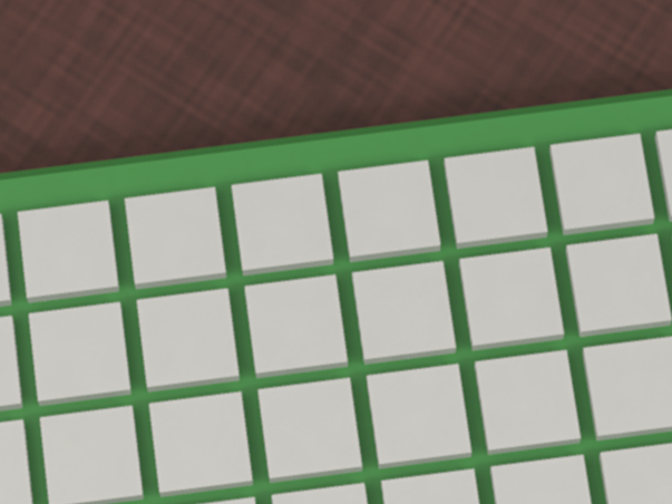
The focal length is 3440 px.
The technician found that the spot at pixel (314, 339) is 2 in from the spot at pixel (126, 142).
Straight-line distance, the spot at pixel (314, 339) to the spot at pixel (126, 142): 2 in.
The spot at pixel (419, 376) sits 20 in from the camera.
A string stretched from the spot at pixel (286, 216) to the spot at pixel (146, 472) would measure 2 in.
